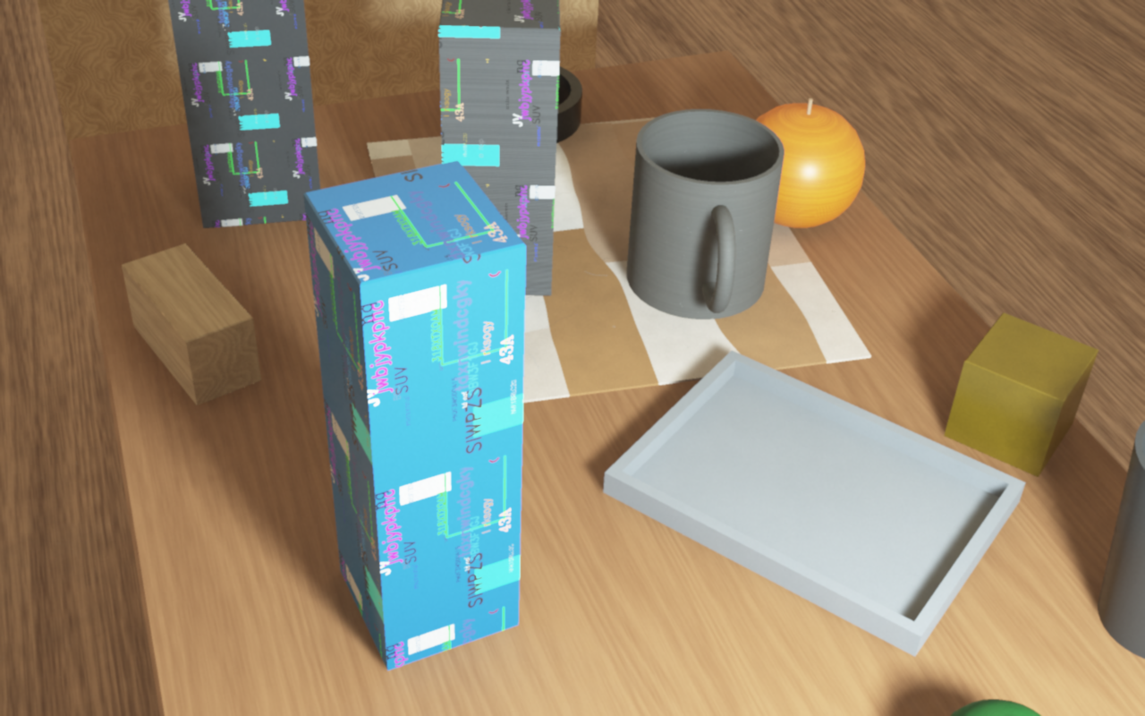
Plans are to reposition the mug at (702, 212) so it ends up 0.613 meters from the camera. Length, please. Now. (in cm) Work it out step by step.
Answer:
Distance from the camera ≈ 84.4 cm
Edges: (697, 319), (713, 110)
Size in the image = √((713 − 697)² + (319 − 110)²) = 210 px
Focal length ≈ 1400 px
Actual size = distance from the camera × size in the image ÷ focal length = 84.4 × 210 ÷ 1400 = 12.7 cm
